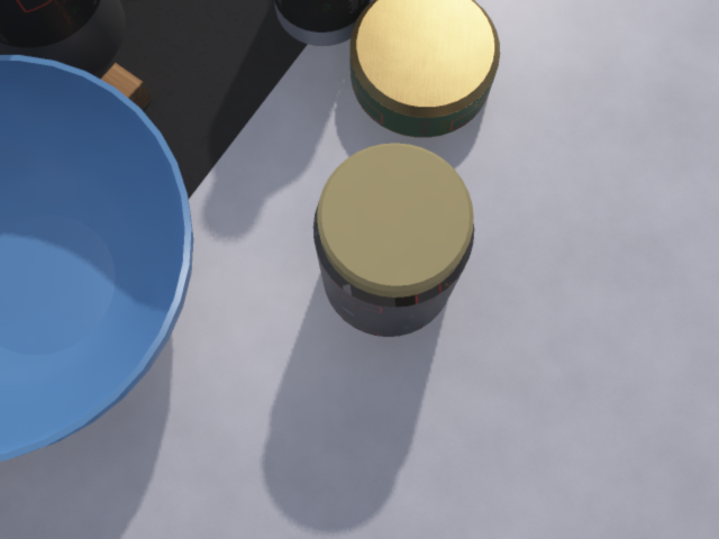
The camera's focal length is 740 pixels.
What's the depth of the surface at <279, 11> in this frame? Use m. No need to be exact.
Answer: Roughly 0.44 m.
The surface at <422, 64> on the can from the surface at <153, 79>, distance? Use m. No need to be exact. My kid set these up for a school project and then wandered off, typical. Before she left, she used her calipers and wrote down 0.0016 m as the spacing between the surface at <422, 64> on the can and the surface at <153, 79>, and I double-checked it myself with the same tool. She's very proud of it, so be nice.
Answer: Roughly 0.16 m. The 0.0016 m figure must have the wrong number or unit.
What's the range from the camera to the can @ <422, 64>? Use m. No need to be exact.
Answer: Roughly 0.41 m.
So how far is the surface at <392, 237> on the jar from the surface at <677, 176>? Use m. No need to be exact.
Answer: Roughly 0.21 m.
